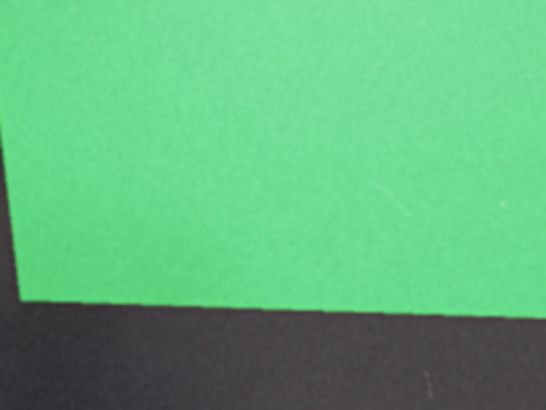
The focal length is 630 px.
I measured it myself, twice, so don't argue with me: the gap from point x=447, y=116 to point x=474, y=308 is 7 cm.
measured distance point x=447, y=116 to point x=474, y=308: 7 cm
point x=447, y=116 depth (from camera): 18 cm
